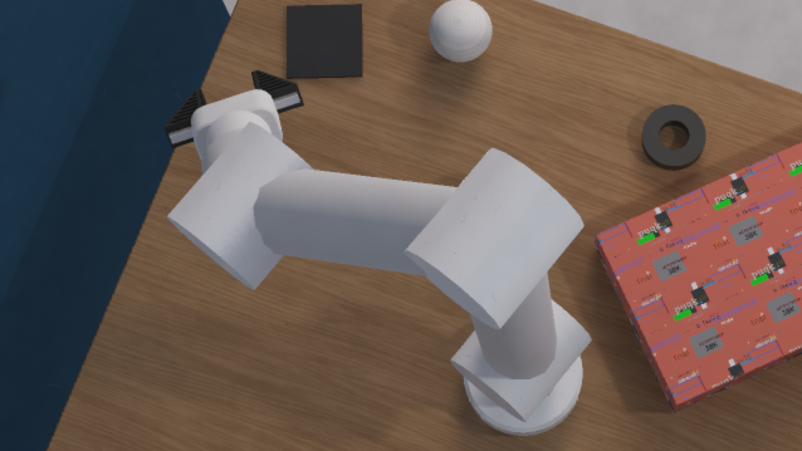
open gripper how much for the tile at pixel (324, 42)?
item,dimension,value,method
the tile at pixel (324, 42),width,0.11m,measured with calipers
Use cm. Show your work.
True span = 11.0 cm (as stated)
There's nothing to calculate: the width is 11.0 cm.
